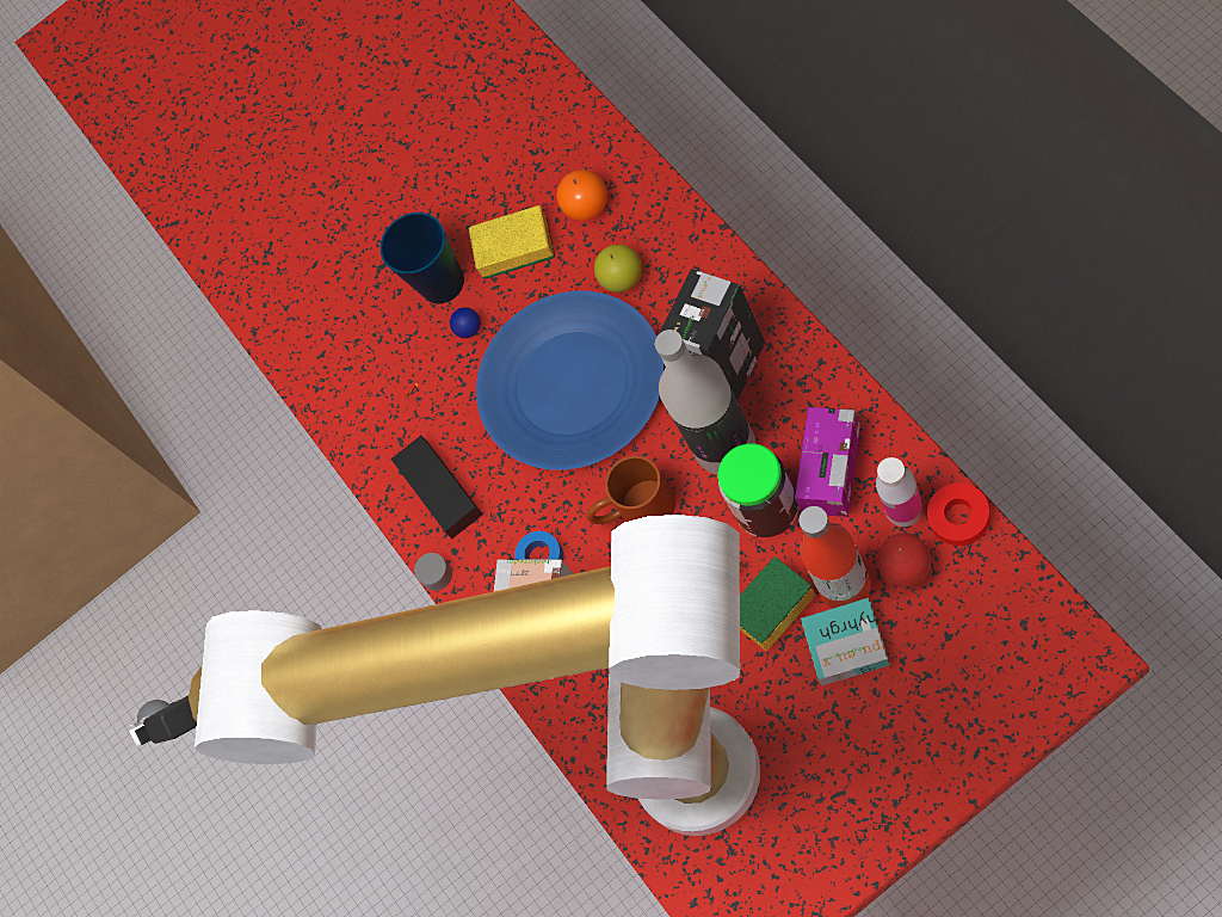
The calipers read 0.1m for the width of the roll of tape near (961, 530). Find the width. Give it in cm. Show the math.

Physical span ~ 10.0 cm, as given
No estimate is needed, so the answer is 10.0 cm.
